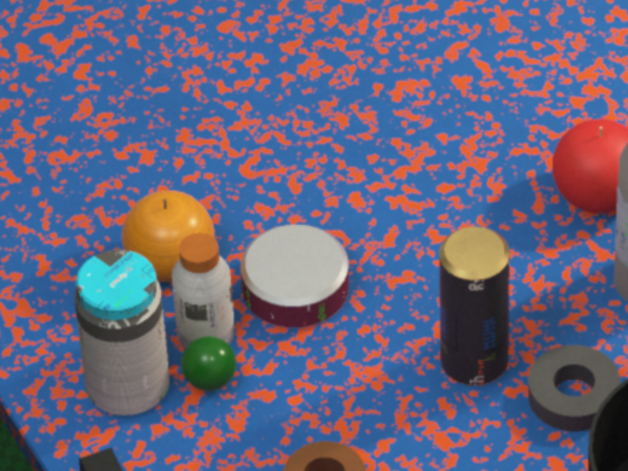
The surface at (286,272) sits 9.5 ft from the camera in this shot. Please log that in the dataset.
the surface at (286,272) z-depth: 9.5 ft.
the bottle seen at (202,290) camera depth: 9.3 ft.
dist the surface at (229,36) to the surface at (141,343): 1.4 ft.
